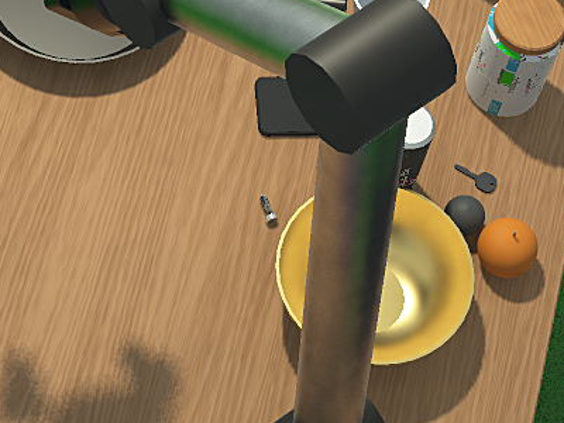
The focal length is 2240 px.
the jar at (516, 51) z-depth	2.26 m
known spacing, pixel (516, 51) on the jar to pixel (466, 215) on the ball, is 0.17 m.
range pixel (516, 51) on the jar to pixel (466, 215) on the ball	0.17 m
